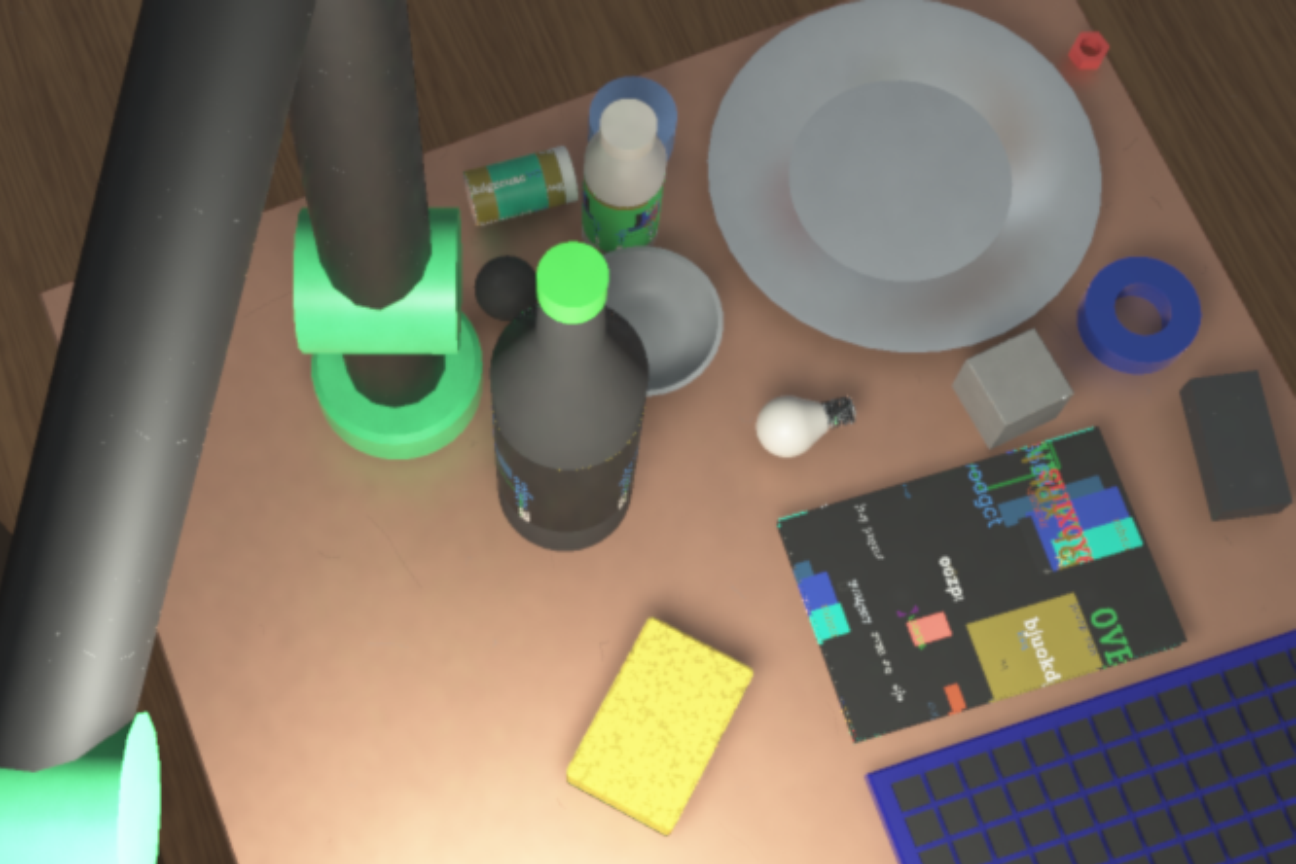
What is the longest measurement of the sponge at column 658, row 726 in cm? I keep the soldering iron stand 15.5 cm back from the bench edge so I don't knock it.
about 9.9 cm

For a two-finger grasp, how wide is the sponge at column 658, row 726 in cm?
about 6.3 cm

